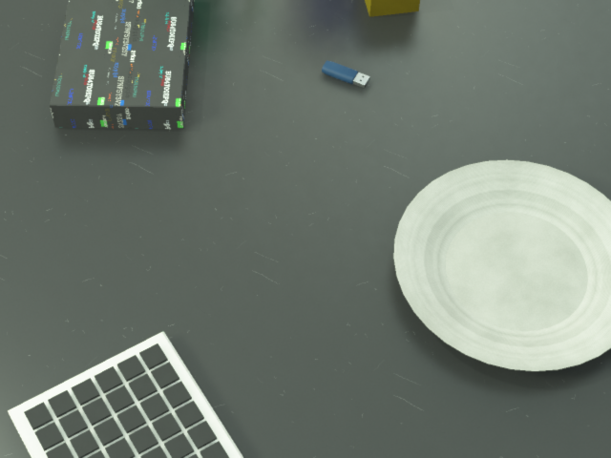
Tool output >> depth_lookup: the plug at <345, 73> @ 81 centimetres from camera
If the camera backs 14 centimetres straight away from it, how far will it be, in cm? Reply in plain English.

It works out to 95 centimetres.

